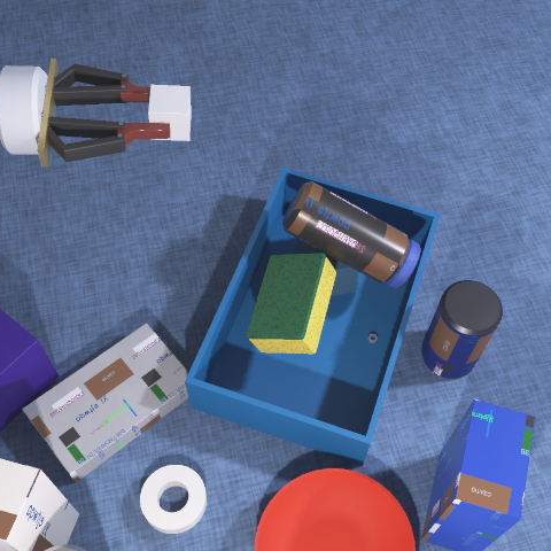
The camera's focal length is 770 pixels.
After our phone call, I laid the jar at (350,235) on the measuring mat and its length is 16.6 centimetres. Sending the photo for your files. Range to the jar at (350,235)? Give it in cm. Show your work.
Actual size = 16.6 cm (from the question)
Opposite edges: (292, 203), (414, 269)
Size in pixels = √((414 − 292)² + (269 − 203)²) = 139 px
Distance from the camera = focal length × actual size / size in pixels = 770 × 16.6 / 139 = 92.0 cm
